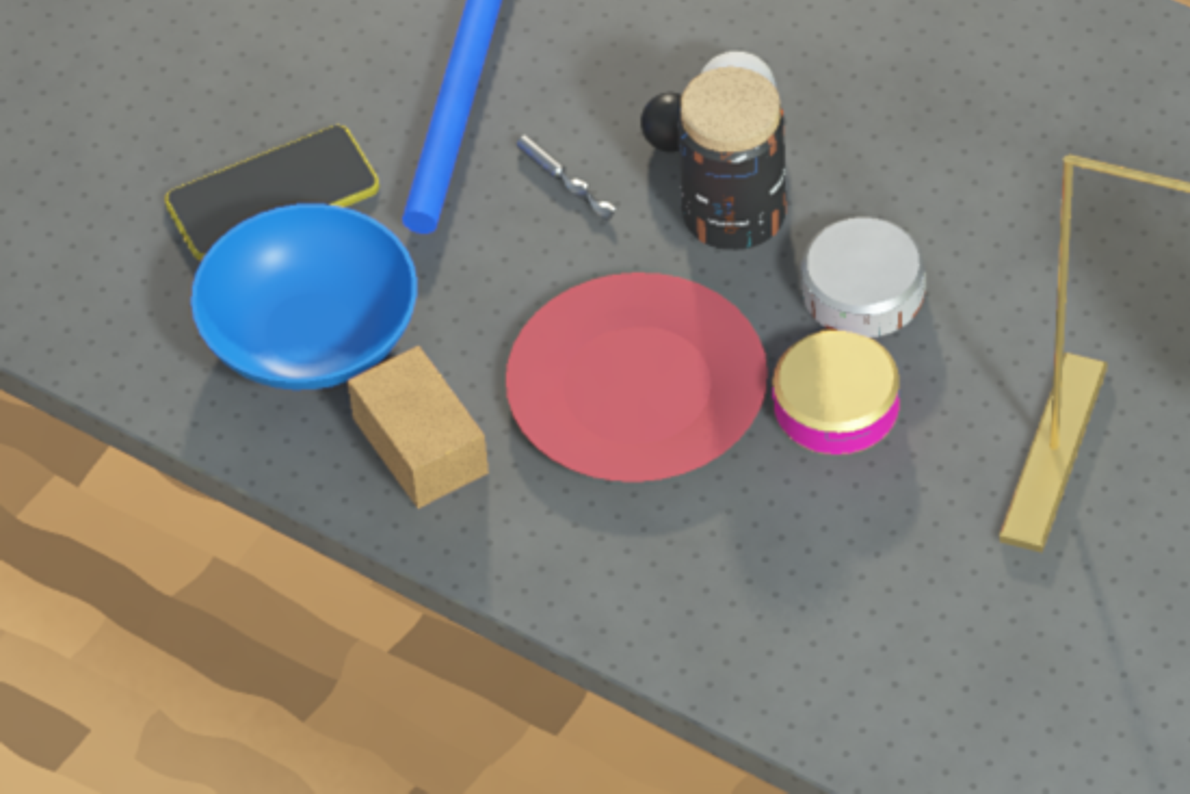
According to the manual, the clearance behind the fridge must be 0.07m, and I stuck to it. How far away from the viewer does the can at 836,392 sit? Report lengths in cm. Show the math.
Real span ≈ 8.3 cm
Edges: (775, 392), (898, 392)
Span in pixels = 898 - 775 = 123 px
Focal length ≈ 4770 px
Distance from the camera = focal length × real span / span in pixels = 4770 × 8.3 / 123 = 321.9 cm
